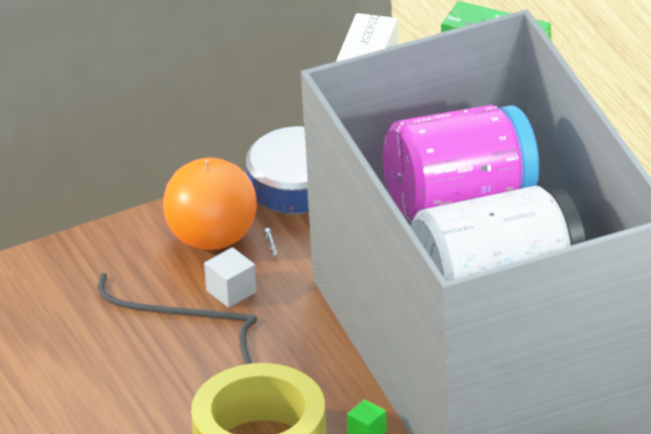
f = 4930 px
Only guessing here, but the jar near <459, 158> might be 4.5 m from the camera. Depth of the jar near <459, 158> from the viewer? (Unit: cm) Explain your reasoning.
Physical span ≈ 12.5 cm
Edge pixels: (385, 176), (533, 134)
Span in the image = √((533 − 385)² + (176 − 134)²) = 154 px
Depth = focal length × physical span ÷ span in the image = 4930 × 12.5 ÷ 154 = 400.2 cm
